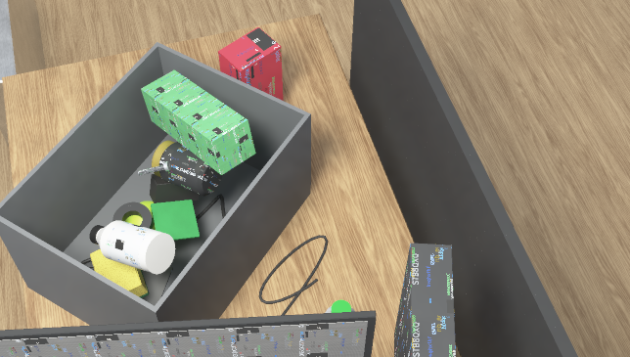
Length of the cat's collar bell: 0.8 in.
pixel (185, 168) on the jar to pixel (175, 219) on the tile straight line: 4.1 in
